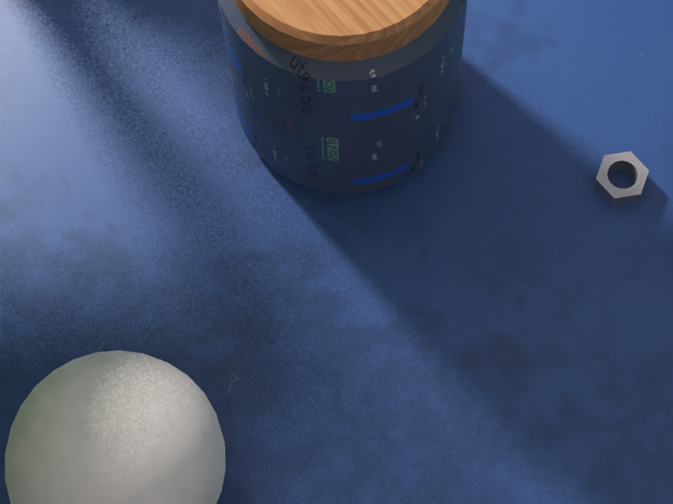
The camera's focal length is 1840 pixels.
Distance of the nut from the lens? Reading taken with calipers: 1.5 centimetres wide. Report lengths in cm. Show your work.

Real size = 1.5 cm (your figure)
Endpoints: (599, 171), (642, 186)
Apparent size = sqrt((642 - 599)^2 + (186 - 171)^2) = 46 px
Depth = focal length * real size / apparent size = 1840 * 1.5 / 46 = 60.0 cm
